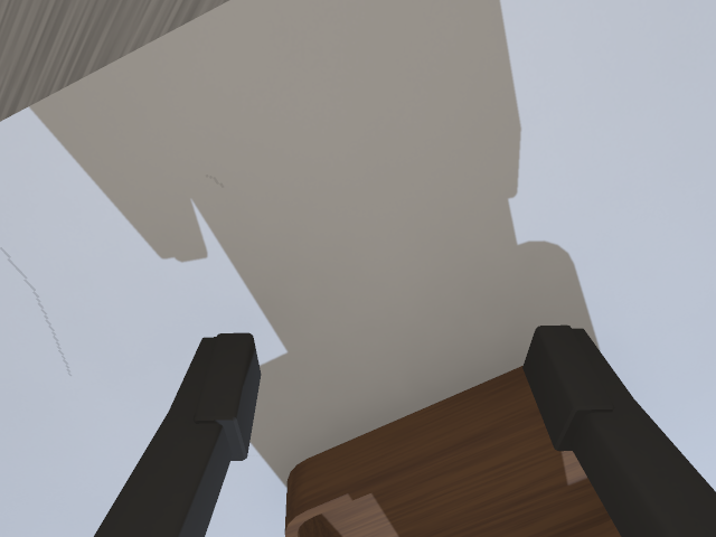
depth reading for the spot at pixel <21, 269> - 102 millimetres
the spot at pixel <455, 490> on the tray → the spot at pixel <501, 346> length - 55 millimetres
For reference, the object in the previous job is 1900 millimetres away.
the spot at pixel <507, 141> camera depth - 99 millimetres
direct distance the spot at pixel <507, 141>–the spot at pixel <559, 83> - 15 millimetres
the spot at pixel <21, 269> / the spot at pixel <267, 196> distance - 57 millimetres
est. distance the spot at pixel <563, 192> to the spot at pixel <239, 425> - 85 millimetres
